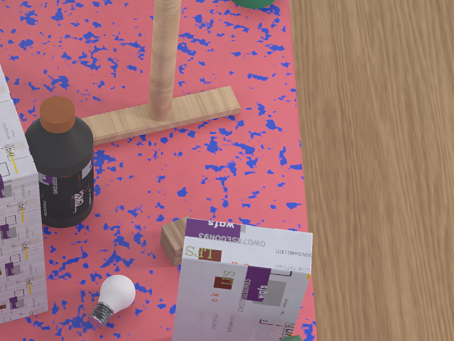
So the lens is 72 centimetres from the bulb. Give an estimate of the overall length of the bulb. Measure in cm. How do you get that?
Distance from the camera ≈ 72.0 cm (your figure)
Edge pixels: (100, 328), (125, 276)
Size in the image = sqrt((125 - 100)^2 + (328 - 276)^2) = 58 px
Focal length ≈ 1100 px
Actual size = distance from the camera * size in the image / focal length = 72.0 * 58 / 1100 = 3.8 cm
